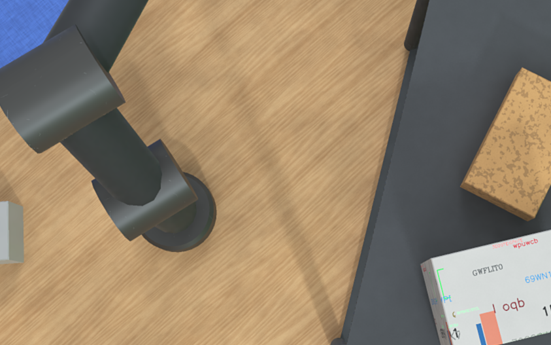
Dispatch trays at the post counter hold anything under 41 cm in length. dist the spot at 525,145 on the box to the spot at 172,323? 44.8 cm
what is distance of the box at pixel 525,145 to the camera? 71.6 cm
